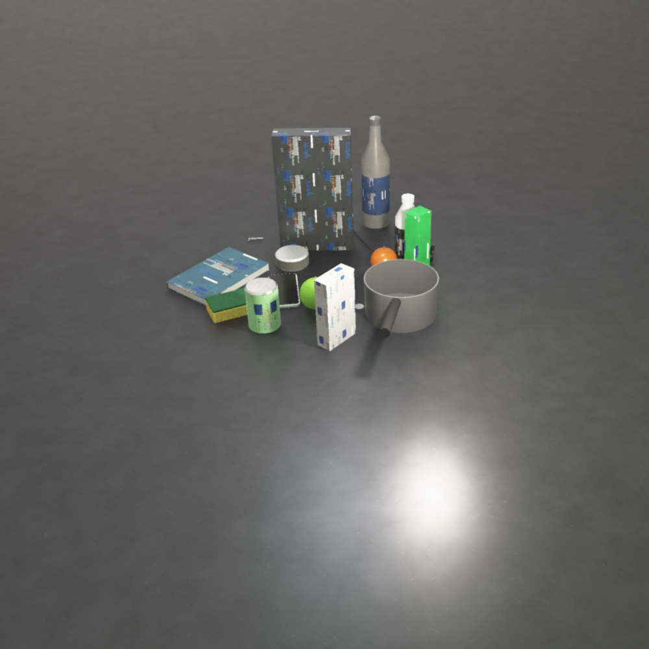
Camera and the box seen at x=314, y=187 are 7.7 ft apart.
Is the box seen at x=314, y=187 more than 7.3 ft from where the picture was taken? yes
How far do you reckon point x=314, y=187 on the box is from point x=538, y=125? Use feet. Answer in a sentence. I get 4.1 ft.
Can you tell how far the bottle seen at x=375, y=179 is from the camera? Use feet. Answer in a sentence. The camera is 8.1 ft from the bottle seen at x=375, y=179.
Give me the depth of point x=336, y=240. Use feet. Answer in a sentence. It's 8 ft away.
